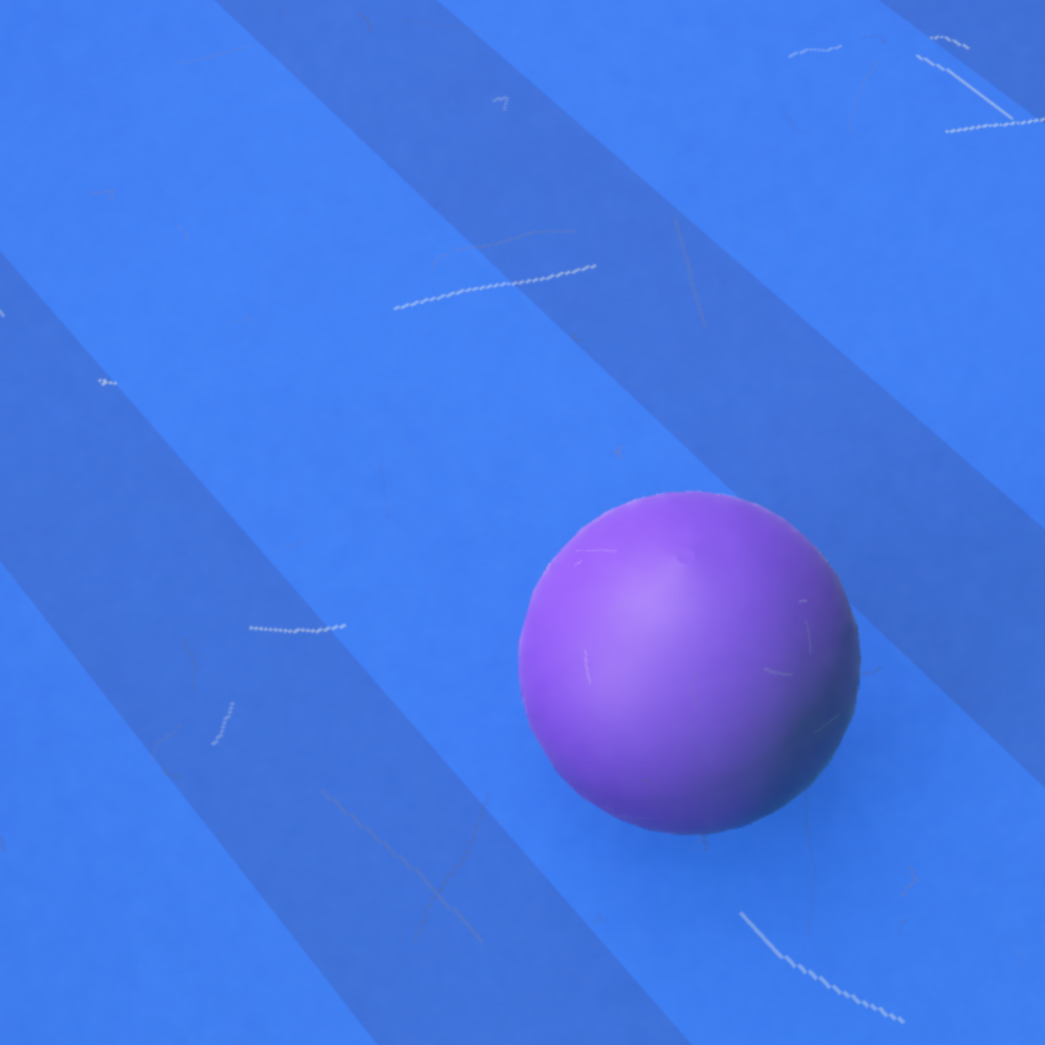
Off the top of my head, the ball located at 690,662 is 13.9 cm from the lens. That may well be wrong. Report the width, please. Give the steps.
Distance from the camera ≈ 19.8 cm
Edge pixels: (518, 662), (860, 662)
Span in pixels = 860 − 518 = 342 px
Focal length ≈ 2510 px
Real span = distance from the camera × span in pixels ÷ focal length = 19.8 × 342 ÷ 2510 = 2.7 cm
